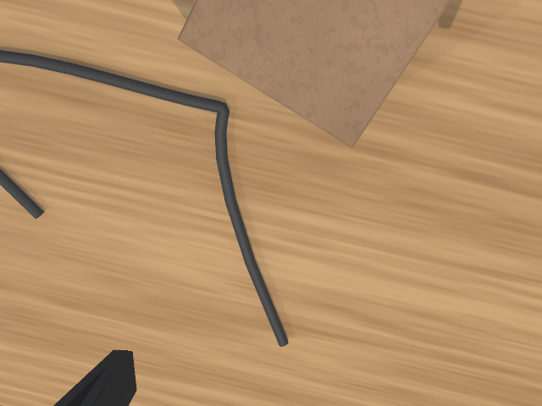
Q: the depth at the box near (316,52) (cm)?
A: 18
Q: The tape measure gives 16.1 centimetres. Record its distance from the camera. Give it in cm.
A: 16.1
